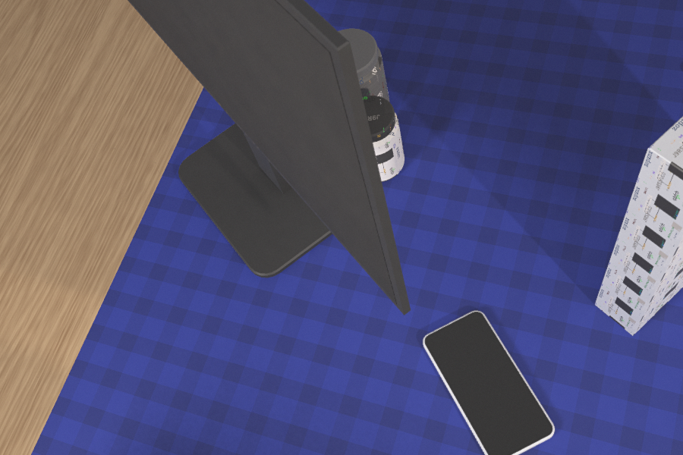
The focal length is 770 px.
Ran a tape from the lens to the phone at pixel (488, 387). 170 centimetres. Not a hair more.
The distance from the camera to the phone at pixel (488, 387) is 170 centimetres.
